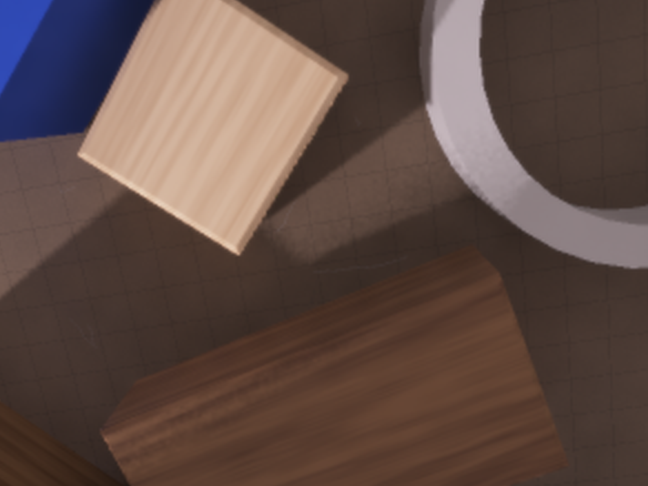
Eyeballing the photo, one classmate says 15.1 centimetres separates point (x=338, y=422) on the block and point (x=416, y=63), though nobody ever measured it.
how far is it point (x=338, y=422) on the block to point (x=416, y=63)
8.4 centimetres
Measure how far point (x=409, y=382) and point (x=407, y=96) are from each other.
6.7 centimetres
